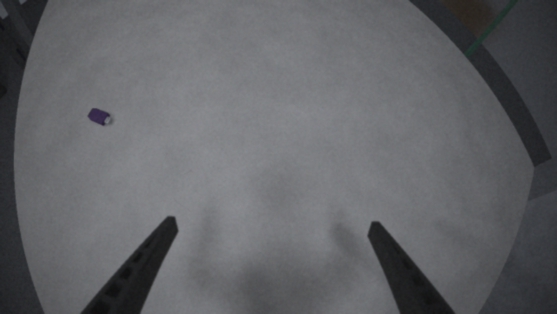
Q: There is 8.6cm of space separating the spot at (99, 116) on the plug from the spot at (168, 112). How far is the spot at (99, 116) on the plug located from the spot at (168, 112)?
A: 8.6cm
